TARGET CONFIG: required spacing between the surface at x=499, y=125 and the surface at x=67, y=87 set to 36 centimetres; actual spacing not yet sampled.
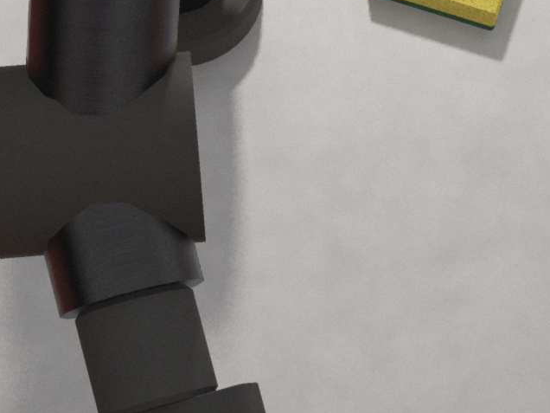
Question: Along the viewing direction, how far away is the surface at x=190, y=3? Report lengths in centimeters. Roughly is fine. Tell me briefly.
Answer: The depth is 133 centimetres.

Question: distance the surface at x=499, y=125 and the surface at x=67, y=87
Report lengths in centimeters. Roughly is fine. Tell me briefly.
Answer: approx 50 centimetres

